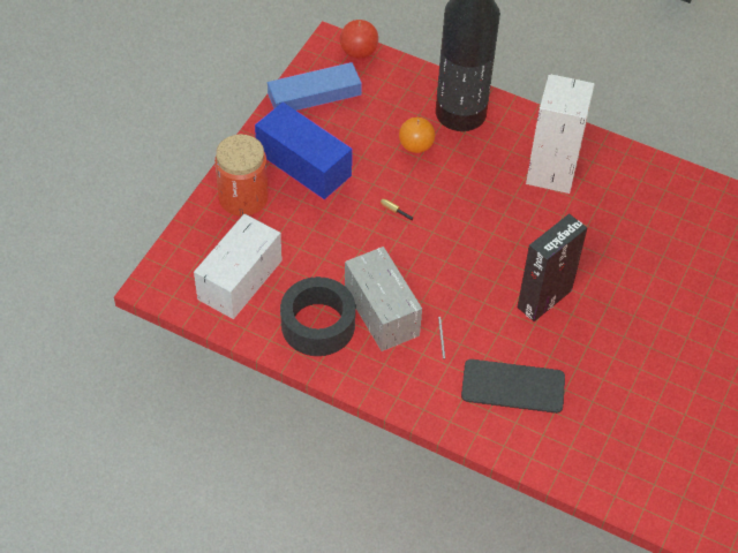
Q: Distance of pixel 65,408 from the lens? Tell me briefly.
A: Looks like 3.09 m.
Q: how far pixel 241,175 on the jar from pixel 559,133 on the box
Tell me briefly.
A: They're about 0.5 m apart.
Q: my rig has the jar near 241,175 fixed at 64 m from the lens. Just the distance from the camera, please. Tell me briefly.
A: About 2.17 m, going by the photo. Is 64 m a typo?
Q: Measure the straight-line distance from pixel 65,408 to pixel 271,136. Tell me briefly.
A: Close to 1.1 m.
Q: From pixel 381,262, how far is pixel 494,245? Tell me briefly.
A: The distance is about 0.22 m.
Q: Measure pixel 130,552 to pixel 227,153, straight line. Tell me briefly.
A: About 1.09 m, straight-line.
